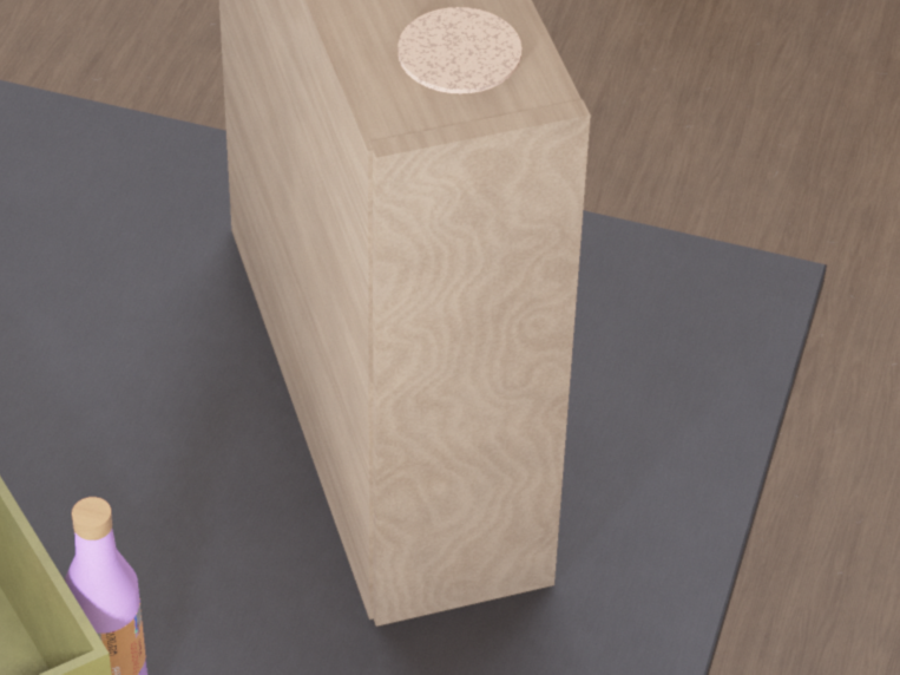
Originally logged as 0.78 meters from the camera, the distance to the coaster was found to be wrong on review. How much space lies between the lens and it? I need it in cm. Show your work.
Actual size: about 9.0 cm
Opposite edges: (398, 50), (520, 50)
Apparent size = 520 - 398 = 122 px
Focal length: about 2730 px
Depth = focal length * actual size / apparent size = 2730 * 9.0 / 122 = 201.4 cm
